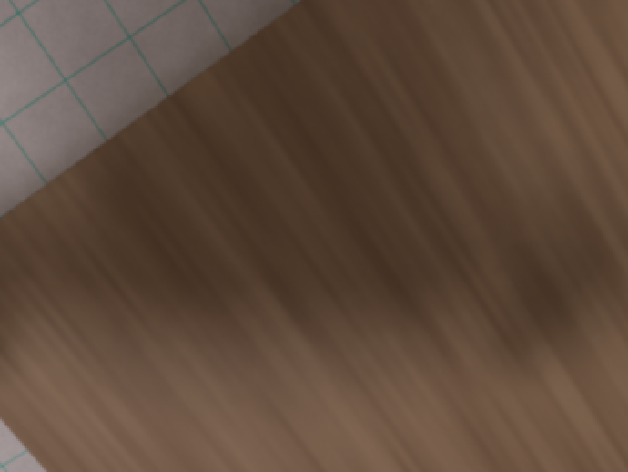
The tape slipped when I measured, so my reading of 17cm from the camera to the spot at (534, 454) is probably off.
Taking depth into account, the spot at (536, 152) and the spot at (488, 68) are 2.2cm apart.
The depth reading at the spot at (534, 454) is 20.7cm.
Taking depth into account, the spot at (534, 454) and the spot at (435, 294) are 4.9cm apart.
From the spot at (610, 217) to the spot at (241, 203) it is 8.3cm.
